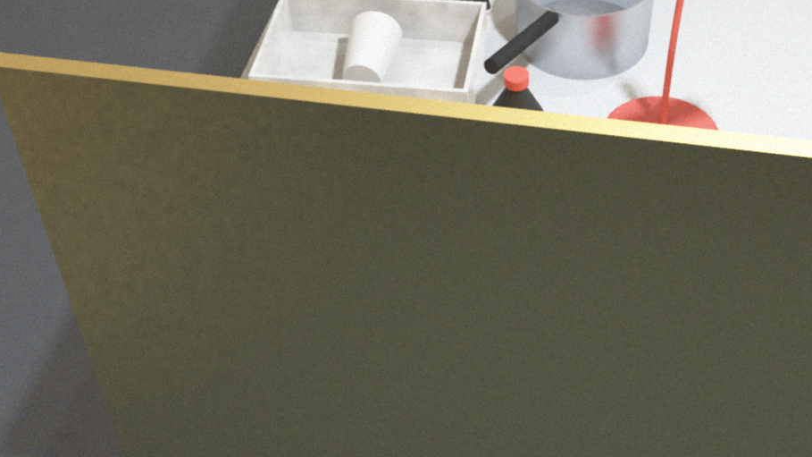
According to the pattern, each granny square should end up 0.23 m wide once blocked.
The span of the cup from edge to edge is 0.07 m.
